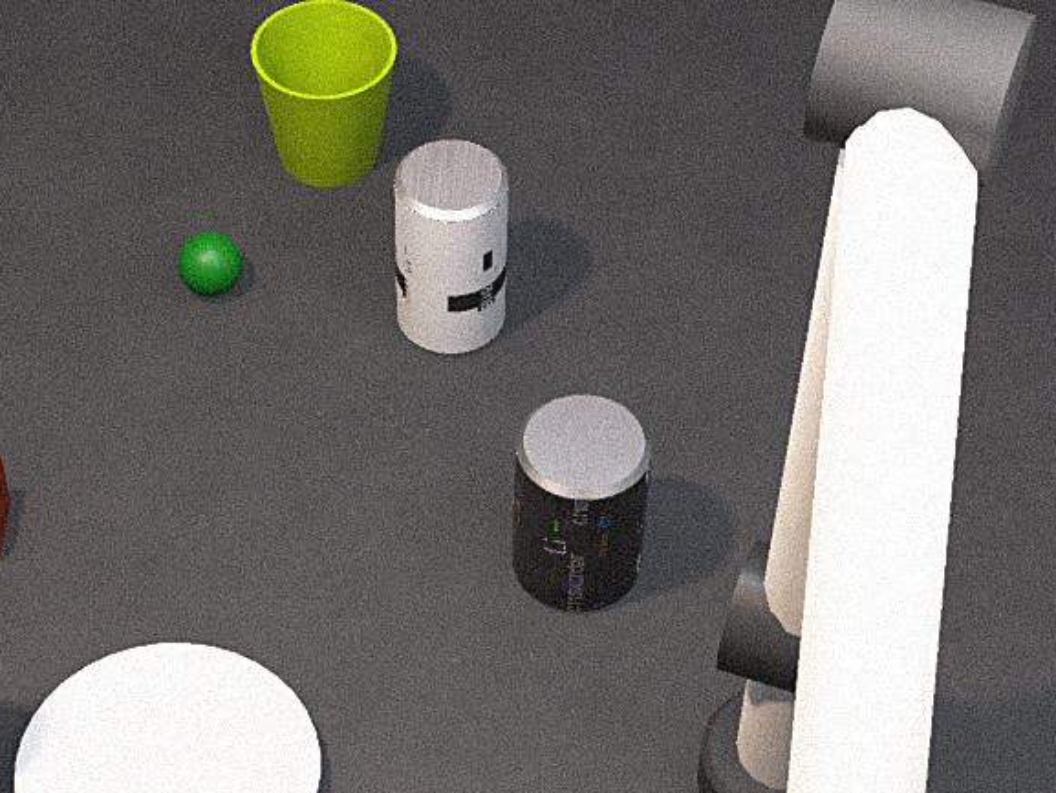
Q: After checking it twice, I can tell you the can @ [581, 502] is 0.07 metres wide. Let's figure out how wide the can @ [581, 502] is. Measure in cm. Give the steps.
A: Real size ≈ 7.0 cm (as stated)
So the width is 7.0 cm.
